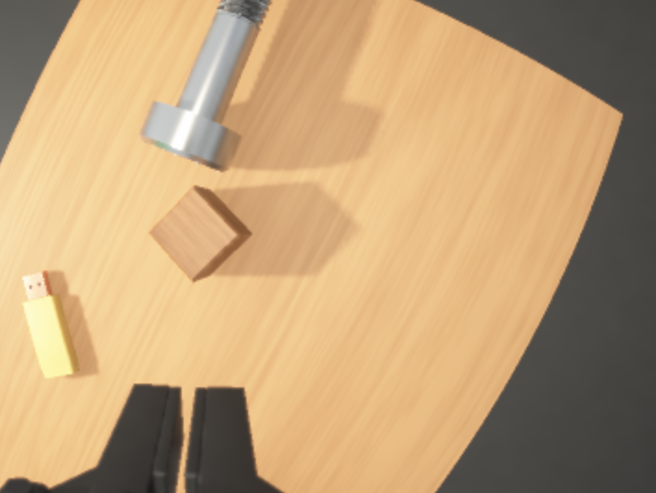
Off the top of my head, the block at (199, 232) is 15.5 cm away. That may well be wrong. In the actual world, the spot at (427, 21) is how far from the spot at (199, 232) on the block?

~13 cm

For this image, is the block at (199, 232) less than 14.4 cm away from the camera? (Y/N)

N

